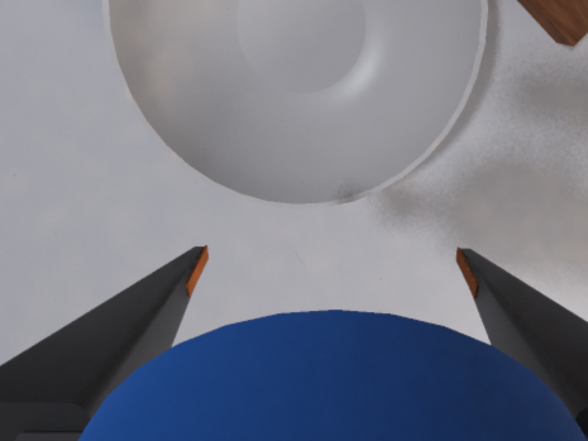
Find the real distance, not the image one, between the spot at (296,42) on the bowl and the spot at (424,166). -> About 11.1 centimeters.
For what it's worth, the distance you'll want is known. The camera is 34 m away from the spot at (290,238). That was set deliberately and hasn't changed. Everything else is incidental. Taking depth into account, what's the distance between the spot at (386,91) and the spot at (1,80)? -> About 22.7 centimeters.
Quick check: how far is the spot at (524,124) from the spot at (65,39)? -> About 27.8 centimeters.
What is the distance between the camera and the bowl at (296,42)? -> About 27.5 centimeters.
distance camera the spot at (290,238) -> I think there's been a mix-up: it looks like 33.5 centimeters, not 34 m.
